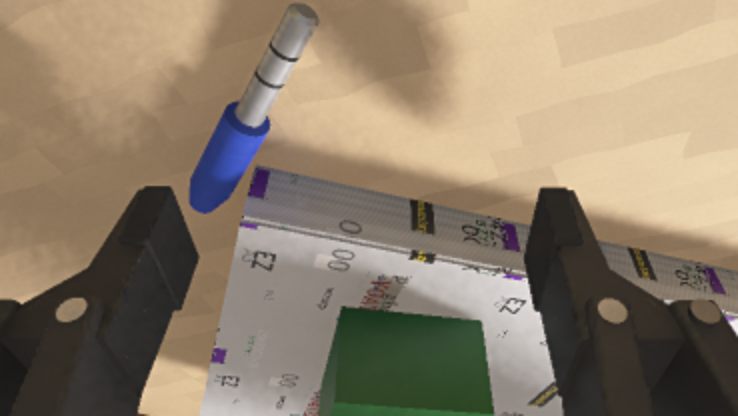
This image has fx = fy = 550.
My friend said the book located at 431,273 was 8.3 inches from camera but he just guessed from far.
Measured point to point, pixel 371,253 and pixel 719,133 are 3.5 inches apart.
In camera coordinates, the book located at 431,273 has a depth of 5.5 inches.
